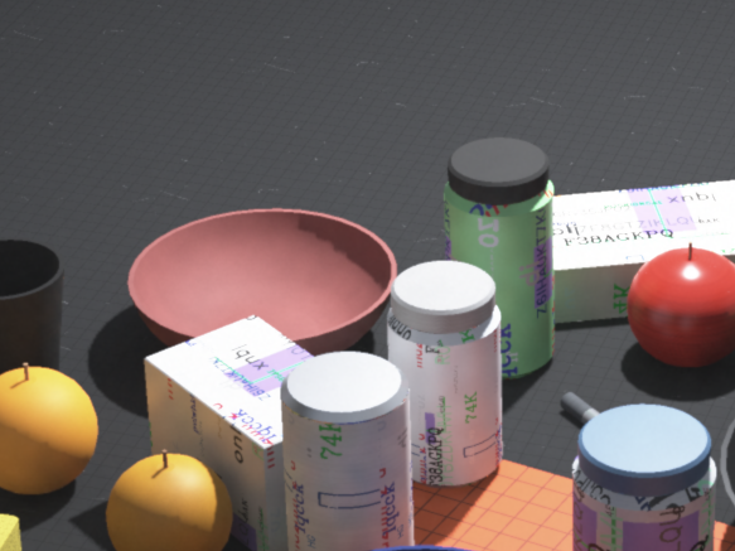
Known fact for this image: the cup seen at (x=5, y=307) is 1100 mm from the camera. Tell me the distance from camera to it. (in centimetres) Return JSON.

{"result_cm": 110}

